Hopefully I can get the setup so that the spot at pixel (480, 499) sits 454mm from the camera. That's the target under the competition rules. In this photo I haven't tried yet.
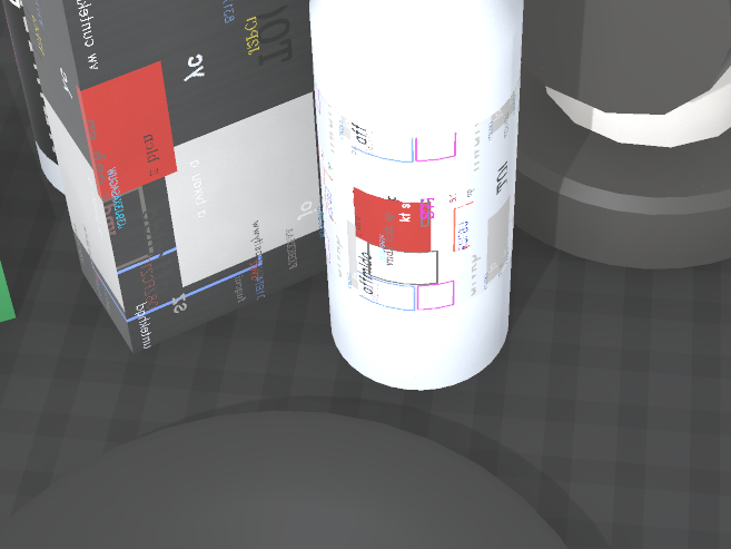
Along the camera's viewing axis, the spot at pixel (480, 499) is 544mm out.
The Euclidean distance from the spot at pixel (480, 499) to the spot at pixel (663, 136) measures 149mm.
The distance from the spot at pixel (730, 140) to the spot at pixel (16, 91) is 268mm.
